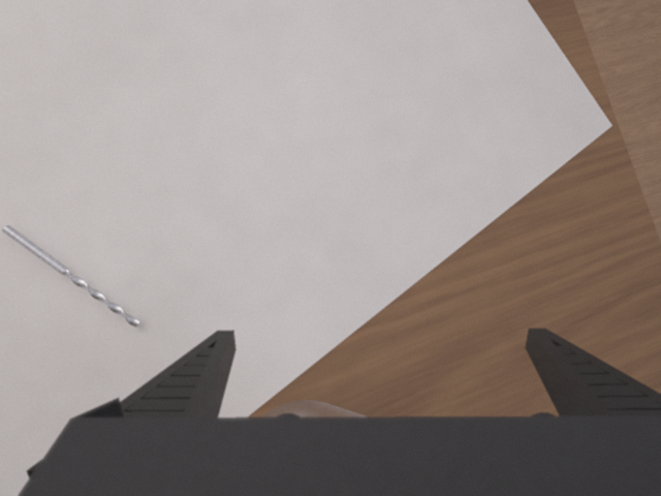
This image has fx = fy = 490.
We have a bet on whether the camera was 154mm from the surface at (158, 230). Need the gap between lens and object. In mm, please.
183
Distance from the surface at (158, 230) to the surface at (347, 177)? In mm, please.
77
